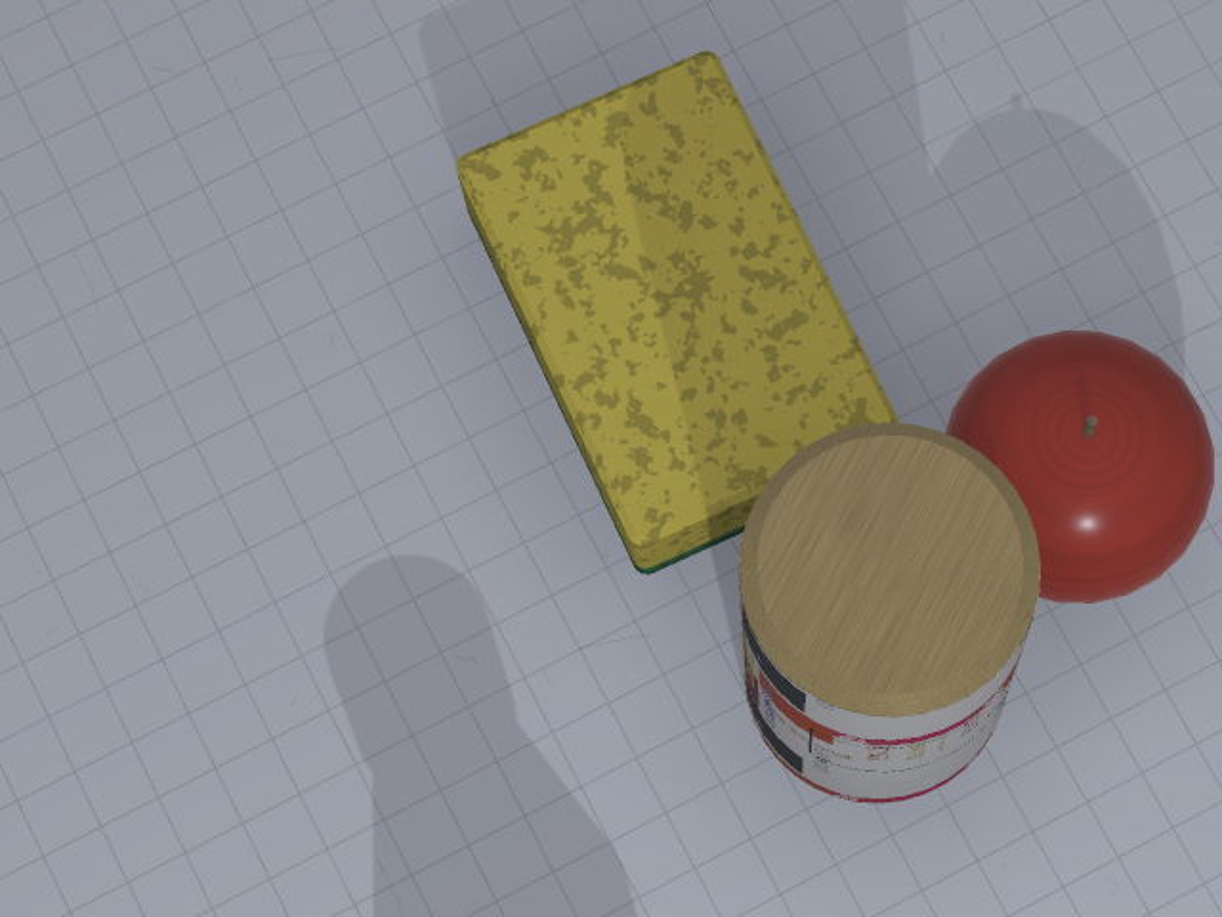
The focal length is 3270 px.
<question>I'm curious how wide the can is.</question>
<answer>63 mm</answer>
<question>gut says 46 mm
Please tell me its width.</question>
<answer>63 mm</answer>
